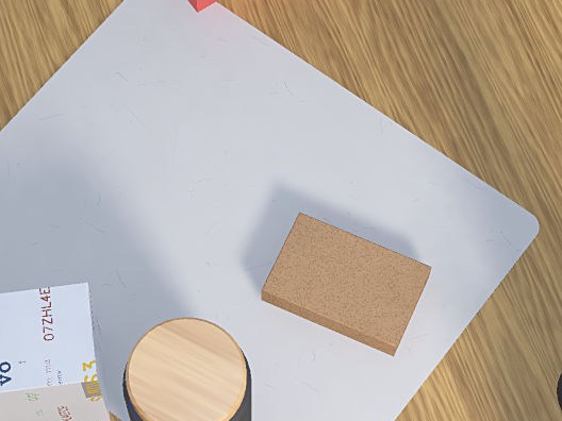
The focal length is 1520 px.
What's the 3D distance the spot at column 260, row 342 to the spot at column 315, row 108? The direct distance between the spot at column 260, row 342 and the spot at column 315, row 108 works out to 19 centimeters.
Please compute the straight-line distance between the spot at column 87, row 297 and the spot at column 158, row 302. Taking depth into account, the spot at column 87, row 297 and the spot at column 158, row 302 are 10.7 centimeters apart.
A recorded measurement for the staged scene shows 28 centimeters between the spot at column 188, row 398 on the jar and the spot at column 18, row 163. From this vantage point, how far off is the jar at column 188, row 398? Along the camera's viewing axis, the jar at column 188, row 398 is 92.5 centimeters out.
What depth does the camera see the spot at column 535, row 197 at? Measured from the camera, the spot at column 535, row 197 is 111.5 centimeters away.
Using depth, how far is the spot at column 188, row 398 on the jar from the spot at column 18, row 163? As the crow flies, the spot at column 188, row 398 on the jar to the spot at column 18, row 163 is 28 centimeters.
